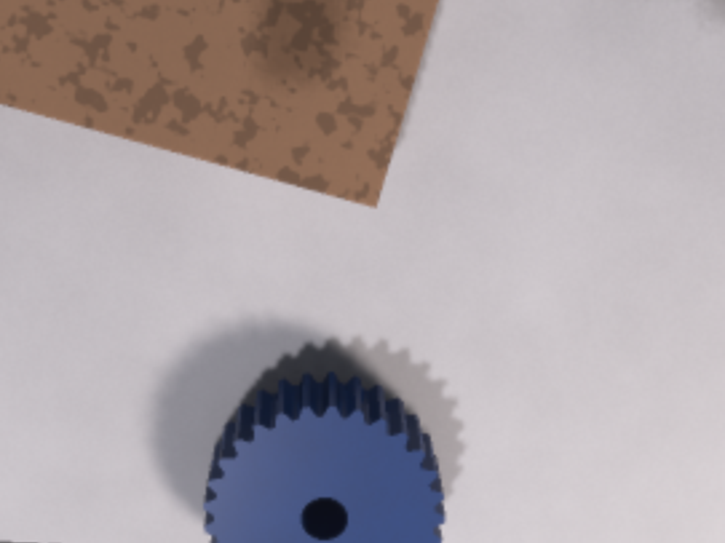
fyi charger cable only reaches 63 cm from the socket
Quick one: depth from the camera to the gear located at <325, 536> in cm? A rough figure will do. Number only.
31
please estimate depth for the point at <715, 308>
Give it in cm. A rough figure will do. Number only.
32
